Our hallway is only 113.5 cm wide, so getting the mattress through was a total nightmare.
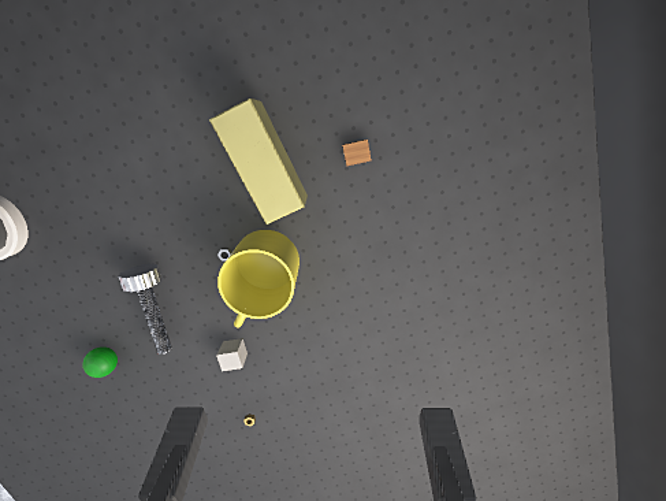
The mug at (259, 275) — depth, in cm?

50.2 cm.

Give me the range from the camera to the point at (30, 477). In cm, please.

63.1 cm.

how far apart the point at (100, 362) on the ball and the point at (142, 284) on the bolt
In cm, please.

15.1 cm.

